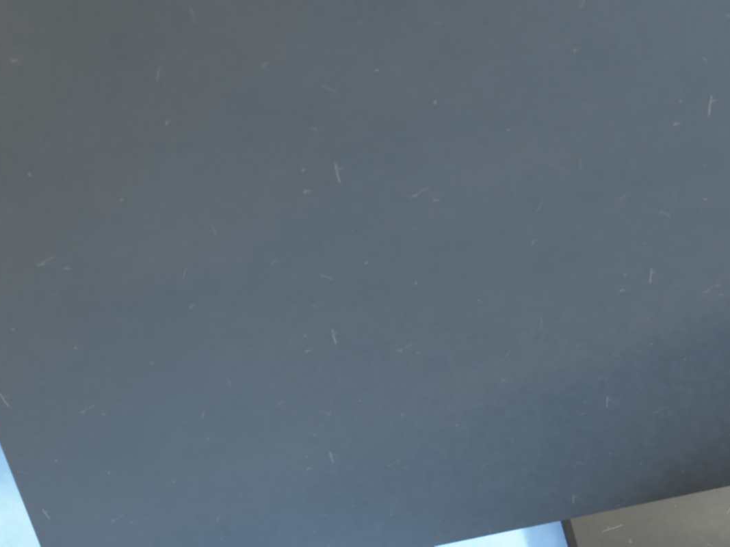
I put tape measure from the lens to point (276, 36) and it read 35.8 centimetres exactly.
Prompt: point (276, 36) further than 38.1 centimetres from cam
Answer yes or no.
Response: no

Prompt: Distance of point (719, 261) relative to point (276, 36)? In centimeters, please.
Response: I get 17.8 centimetres.

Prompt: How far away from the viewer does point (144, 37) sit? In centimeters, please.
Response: 34.9 centimetres from the camera.

